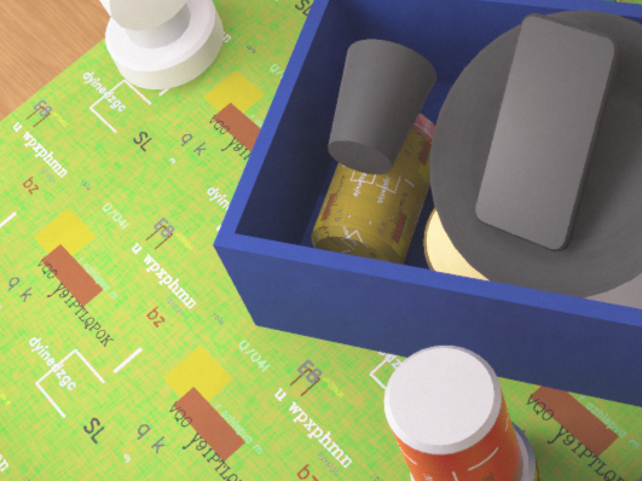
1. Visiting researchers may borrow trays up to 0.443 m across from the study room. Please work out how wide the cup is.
About 0.061 m.
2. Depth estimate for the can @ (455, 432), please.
About 0.99 m.
